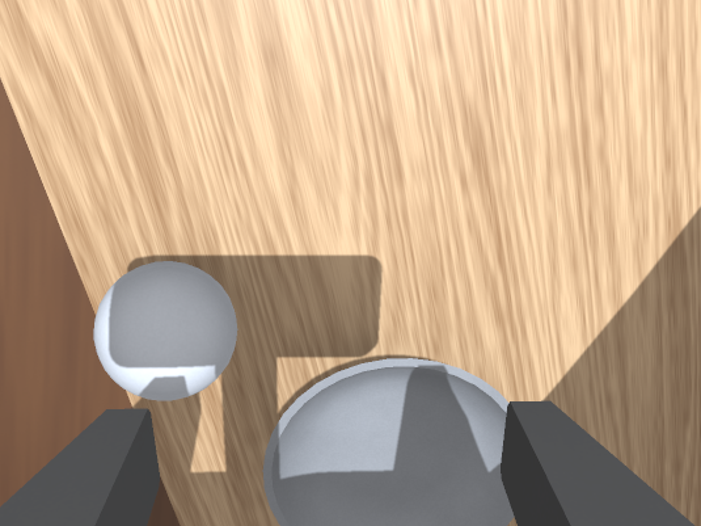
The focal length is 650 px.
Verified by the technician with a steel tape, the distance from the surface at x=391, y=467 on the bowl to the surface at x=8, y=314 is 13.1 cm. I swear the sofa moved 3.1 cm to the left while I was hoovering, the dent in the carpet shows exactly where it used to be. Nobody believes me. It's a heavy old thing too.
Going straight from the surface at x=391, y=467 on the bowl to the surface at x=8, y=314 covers 13.1 cm.
